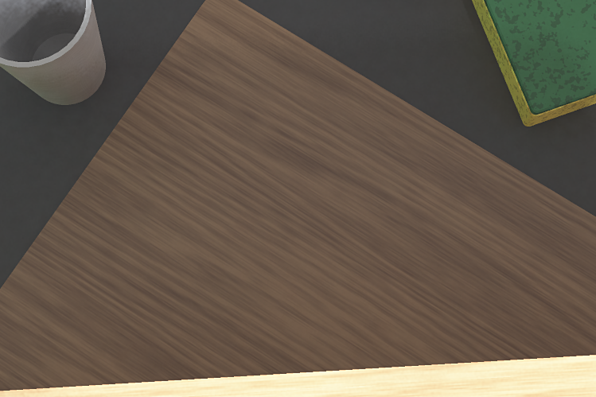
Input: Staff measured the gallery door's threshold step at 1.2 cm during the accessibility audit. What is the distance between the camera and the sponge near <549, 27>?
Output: 69.4 cm
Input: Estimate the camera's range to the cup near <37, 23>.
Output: 70.7 cm
